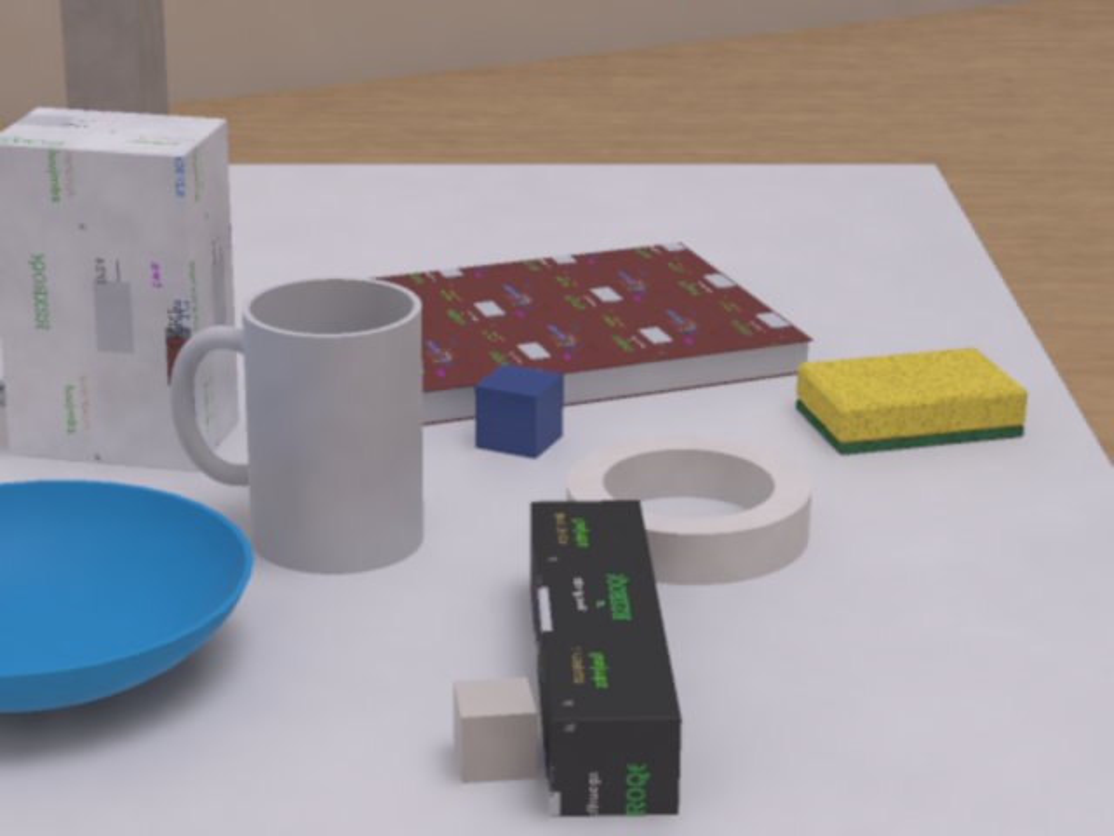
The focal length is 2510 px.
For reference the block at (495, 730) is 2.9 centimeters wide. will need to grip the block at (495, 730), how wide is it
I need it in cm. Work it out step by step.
Actual size ≈ 2.9 cm (given)
Answer: 2.9 cm
